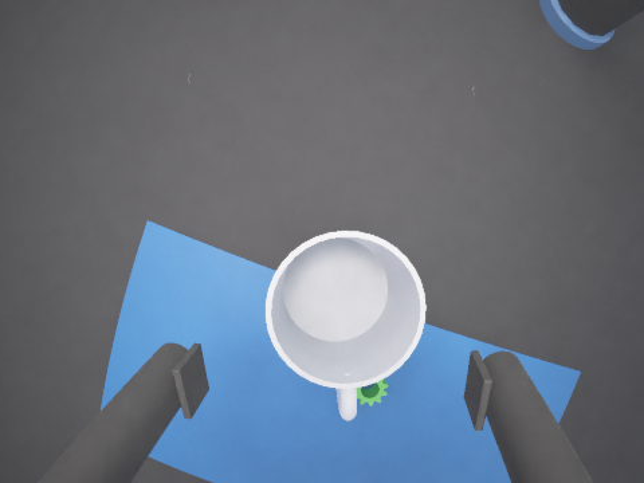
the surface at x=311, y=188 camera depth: 302 millimeters.
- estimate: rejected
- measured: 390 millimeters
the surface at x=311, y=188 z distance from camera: 390 millimeters.
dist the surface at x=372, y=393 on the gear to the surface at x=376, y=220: 175 millimeters.
